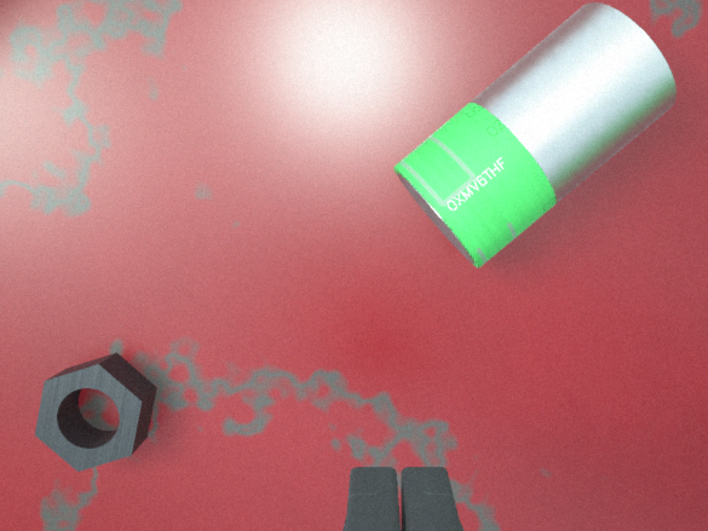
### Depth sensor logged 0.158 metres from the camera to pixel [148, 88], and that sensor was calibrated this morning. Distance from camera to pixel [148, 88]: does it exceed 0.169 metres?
No

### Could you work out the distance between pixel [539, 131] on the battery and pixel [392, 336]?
Taking depth into account, pixel [539, 131] on the battery and pixel [392, 336] are 0.061 metres apart.

